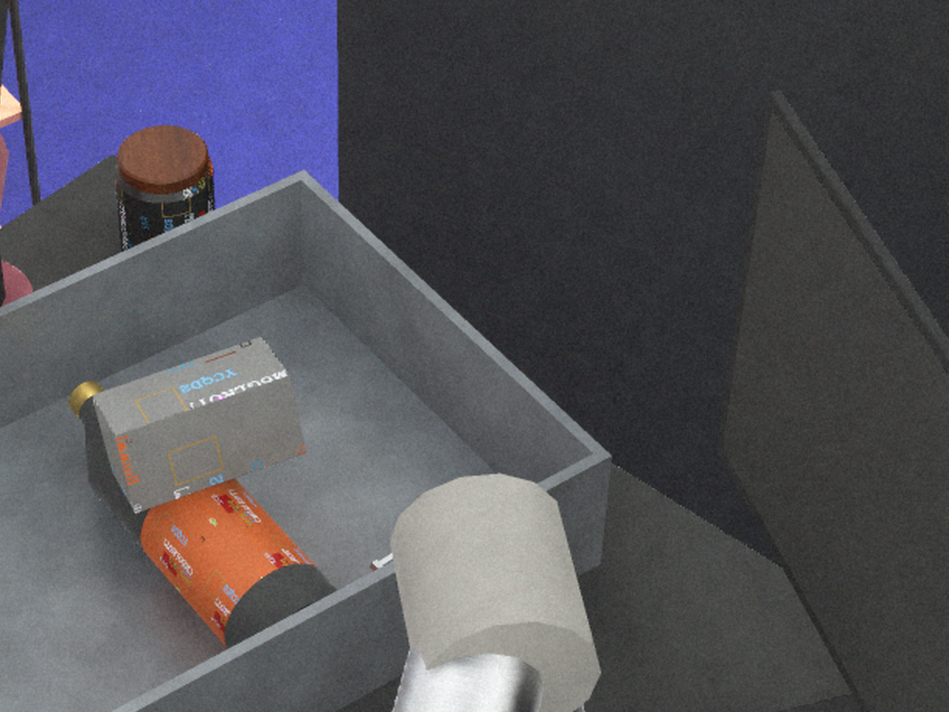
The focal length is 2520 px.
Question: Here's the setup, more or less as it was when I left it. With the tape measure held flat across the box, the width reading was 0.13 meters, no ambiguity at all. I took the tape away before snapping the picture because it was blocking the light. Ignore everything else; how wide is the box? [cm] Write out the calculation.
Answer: Physical span = 13.0 cm, as given
No estimate is needed, so the answer is 13.0 cm.
